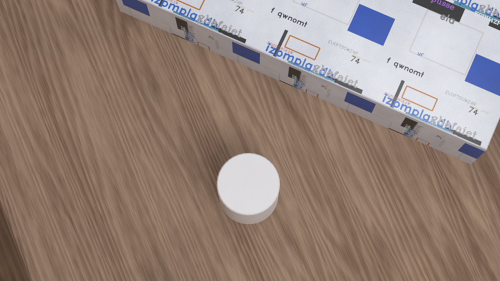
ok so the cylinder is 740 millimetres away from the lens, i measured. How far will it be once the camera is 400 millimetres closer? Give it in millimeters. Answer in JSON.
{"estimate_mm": 340}
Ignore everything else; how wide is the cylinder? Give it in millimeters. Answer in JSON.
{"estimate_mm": 43}
